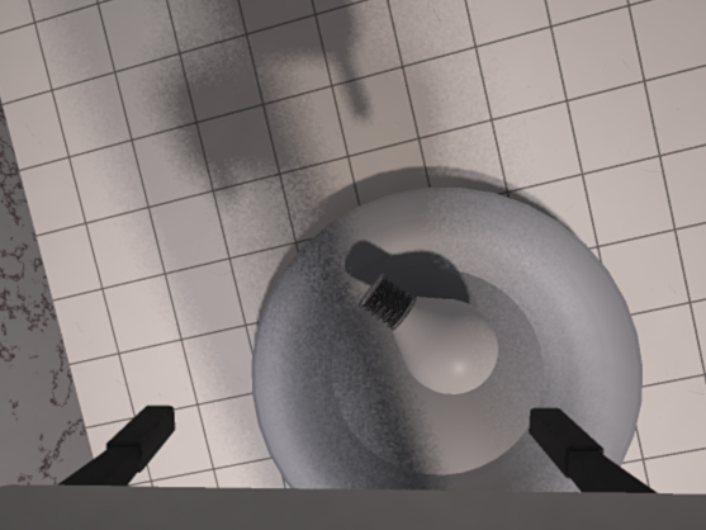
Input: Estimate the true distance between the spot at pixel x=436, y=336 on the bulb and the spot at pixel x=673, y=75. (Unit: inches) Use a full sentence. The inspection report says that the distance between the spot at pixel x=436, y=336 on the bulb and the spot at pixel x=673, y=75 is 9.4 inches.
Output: Measured point to point, the spot at pixel x=436, y=336 on the bulb and the spot at pixel x=673, y=75 are 9.4 inches apart.
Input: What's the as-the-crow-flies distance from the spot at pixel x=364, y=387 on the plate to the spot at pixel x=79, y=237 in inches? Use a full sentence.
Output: Measured in 3D, the distance from the spot at pixel x=364, y=387 on the plate to the spot at pixel x=79, y=237 is 9.5 inches.
